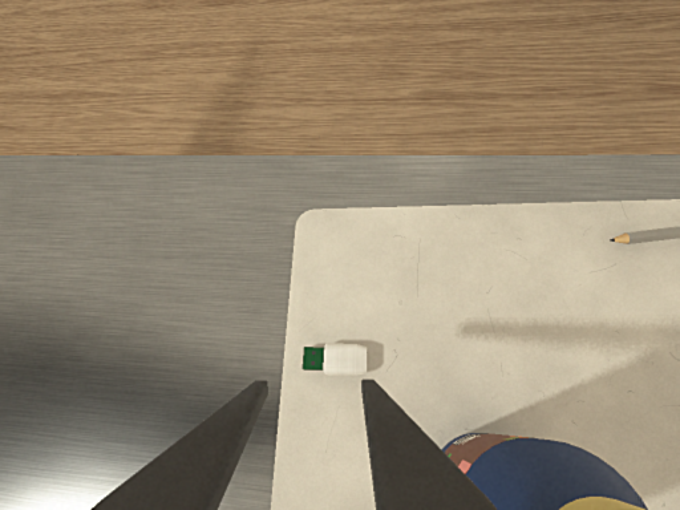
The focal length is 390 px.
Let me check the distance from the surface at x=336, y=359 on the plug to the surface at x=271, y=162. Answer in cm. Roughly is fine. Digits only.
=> 15
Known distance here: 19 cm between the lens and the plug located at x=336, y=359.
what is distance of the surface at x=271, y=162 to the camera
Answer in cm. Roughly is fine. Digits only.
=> 25
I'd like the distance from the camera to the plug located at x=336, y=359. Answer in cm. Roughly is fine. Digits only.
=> 19
